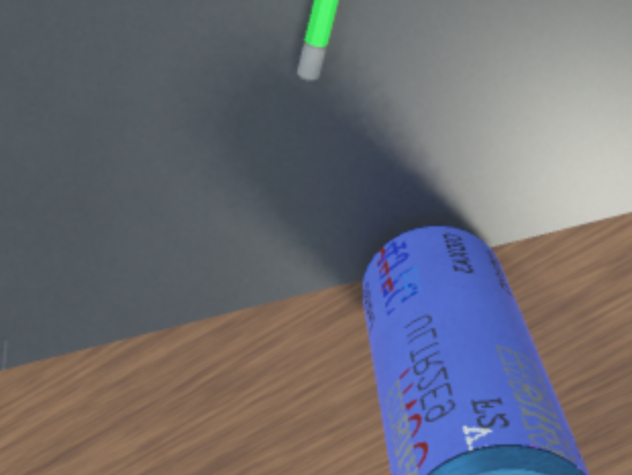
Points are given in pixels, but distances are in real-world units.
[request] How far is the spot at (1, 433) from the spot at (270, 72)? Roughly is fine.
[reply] Around 19cm.
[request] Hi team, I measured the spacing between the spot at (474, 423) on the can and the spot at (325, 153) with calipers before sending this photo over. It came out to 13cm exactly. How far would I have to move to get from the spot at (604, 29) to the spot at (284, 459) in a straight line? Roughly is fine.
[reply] Around 22cm.
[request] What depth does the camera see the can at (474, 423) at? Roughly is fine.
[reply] Around 29cm.
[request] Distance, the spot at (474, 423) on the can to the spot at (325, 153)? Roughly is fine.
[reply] 13cm.
